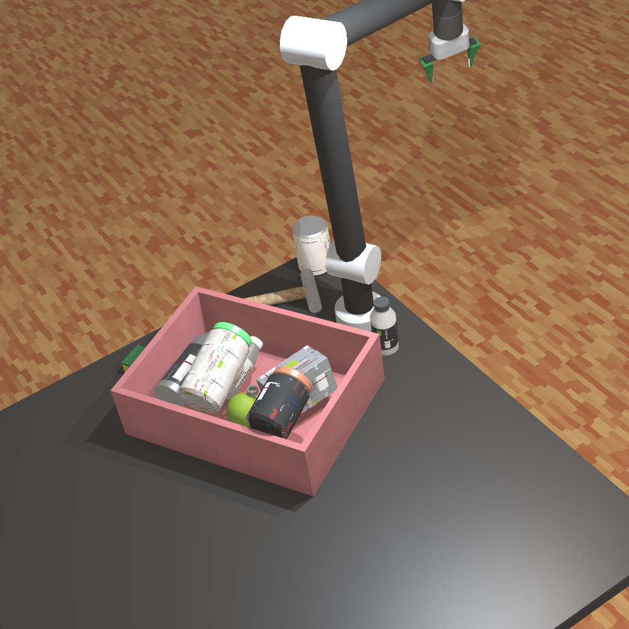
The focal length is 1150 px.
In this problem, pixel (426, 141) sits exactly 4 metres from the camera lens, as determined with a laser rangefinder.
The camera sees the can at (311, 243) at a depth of 2.29 metres.
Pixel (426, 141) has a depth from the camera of 4 metres.
